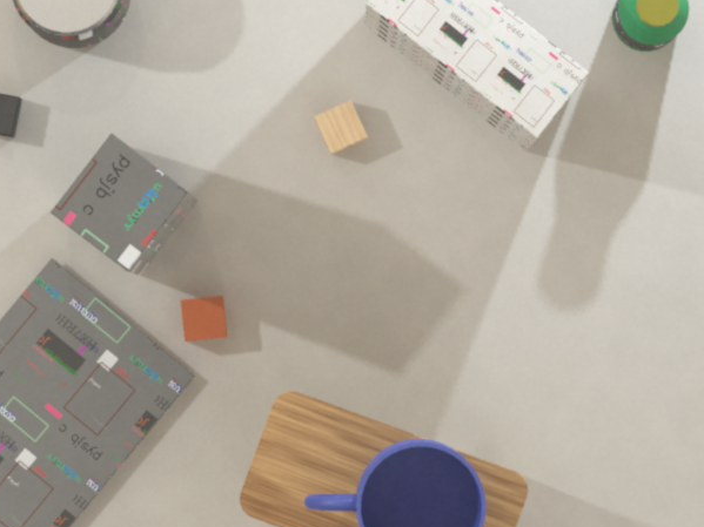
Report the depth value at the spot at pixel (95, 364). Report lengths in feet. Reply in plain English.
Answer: Measured from the camera, the spot at pixel (95, 364) is 11.6 feet away.
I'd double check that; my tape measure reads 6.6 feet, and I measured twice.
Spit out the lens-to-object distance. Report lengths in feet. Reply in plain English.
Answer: The scene depth at the spot at pixel (95, 364) is 6.6 feet.
